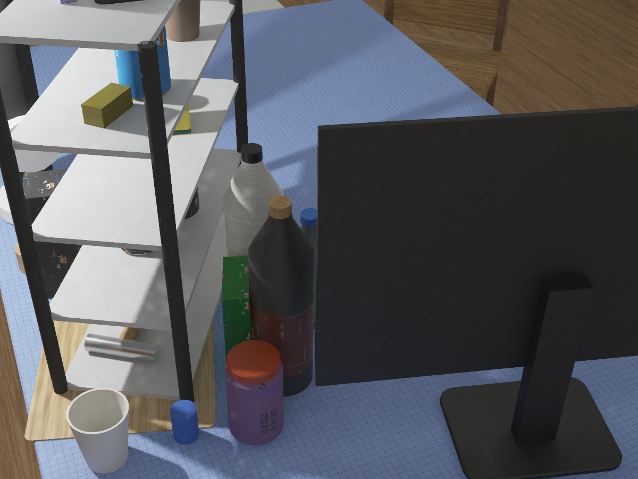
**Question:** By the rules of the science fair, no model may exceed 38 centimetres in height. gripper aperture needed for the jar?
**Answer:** About 7.4 centimetres.

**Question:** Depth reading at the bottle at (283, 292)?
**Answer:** About 115.9 centimetres.

